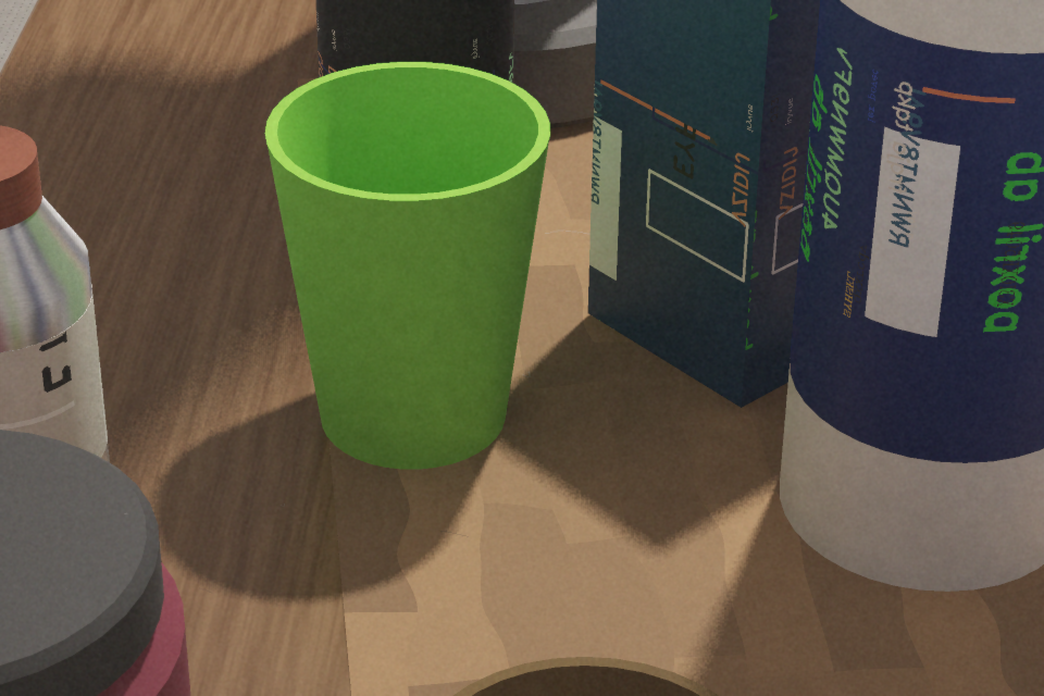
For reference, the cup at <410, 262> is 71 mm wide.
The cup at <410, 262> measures 71 mm across.
